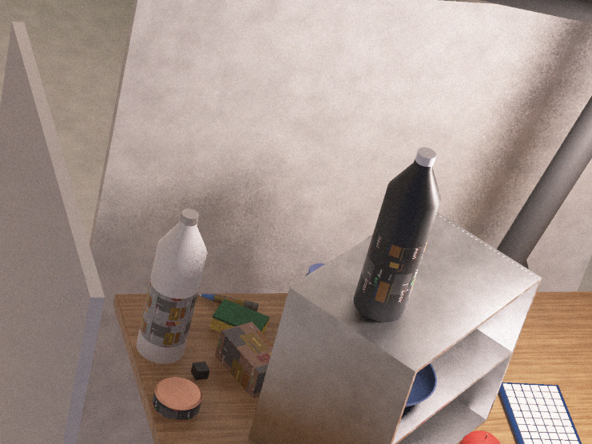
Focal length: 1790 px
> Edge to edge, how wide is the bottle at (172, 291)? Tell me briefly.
0.08 m wide.
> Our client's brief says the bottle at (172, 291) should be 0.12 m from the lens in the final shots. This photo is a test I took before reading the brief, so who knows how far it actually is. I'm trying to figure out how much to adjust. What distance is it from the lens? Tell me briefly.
Approximately 3.15 m.
